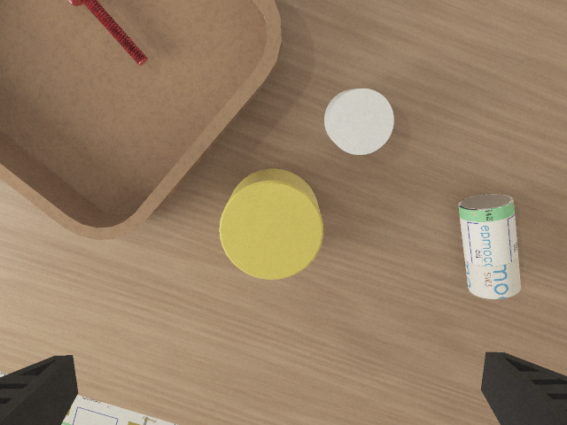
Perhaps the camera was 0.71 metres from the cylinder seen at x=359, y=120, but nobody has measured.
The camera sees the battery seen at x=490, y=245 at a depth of 0.22 metres.
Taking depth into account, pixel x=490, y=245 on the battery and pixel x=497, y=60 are 0.09 metres apart.
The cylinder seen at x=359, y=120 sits 0.2 metres from the camera.
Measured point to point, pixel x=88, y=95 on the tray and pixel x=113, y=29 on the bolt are 0.04 metres apart.
